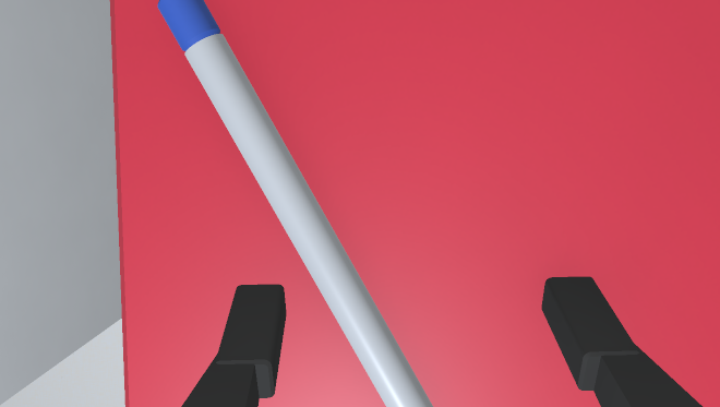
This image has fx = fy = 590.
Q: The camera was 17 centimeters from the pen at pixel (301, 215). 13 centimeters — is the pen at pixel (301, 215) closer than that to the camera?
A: No.
